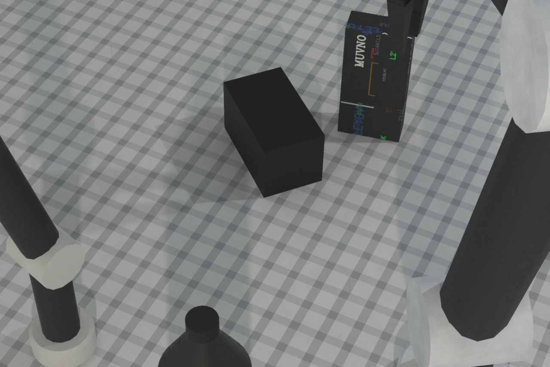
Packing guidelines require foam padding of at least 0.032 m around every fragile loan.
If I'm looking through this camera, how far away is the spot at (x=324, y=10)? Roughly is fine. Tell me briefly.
The spot at (x=324, y=10) is at a depth of 1.8 m.

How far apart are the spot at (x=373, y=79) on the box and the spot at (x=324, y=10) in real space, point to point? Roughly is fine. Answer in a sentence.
From the spot at (x=373, y=79) on the box to the spot at (x=324, y=10) it is 0.31 m.

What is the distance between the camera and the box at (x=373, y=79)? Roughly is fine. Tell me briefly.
The box at (x=373, y=79) sits 1.52 m from the camera.

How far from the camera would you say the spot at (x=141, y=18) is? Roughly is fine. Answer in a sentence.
Relative to the camera, the spot at (x=141, y=18) sits at a depth of 1.77 m.

